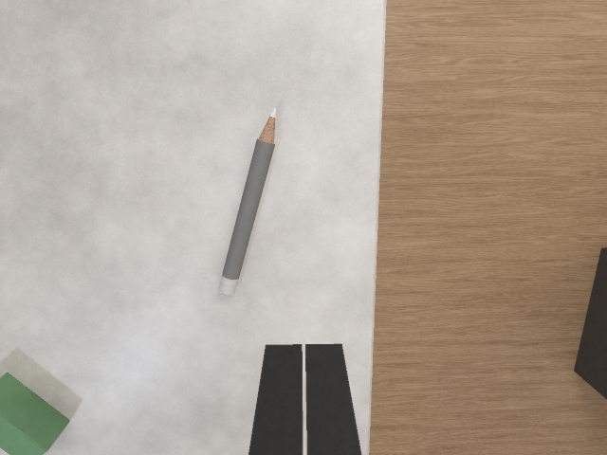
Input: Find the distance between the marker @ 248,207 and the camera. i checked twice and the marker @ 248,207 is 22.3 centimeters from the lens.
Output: 22.3 centimeters
